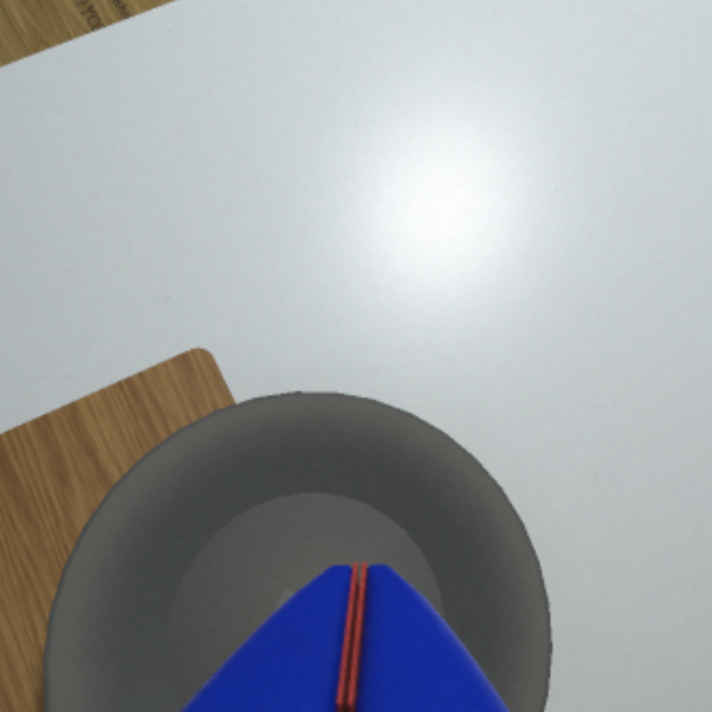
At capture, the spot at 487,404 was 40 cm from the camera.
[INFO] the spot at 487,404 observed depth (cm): 40
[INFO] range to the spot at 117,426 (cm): 39
